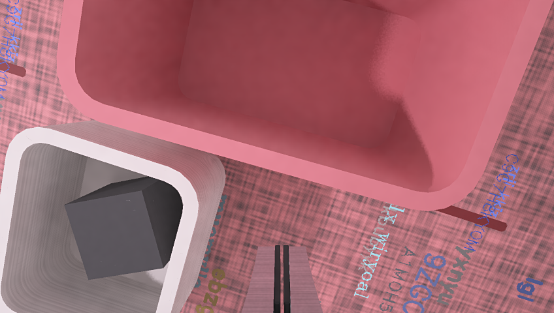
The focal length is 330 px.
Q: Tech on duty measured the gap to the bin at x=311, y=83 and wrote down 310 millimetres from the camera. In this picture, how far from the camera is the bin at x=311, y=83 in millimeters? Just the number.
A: 310
